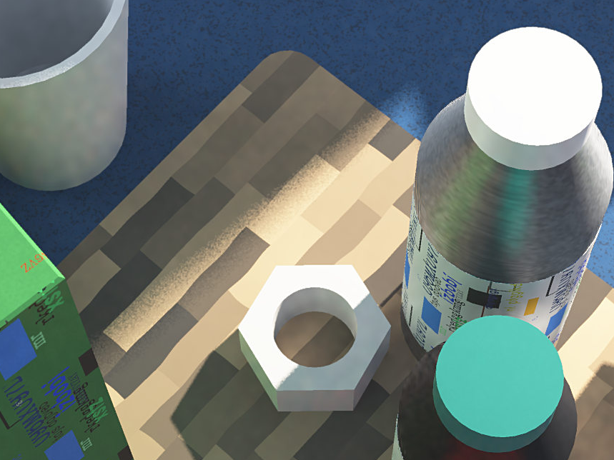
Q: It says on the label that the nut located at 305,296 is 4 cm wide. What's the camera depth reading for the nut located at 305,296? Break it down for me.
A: True span = 4.0 cm (from the question)
Edge pixels: (239, 339), (390, 337)
Span in pixels = √((390 - 239)² + (339 - 337)²) = 151 px
Focal length ≈ 1710 px
Distance = focal length × true span / span in pixels = 1710 × 4.0 / 151 = 45.3 cm
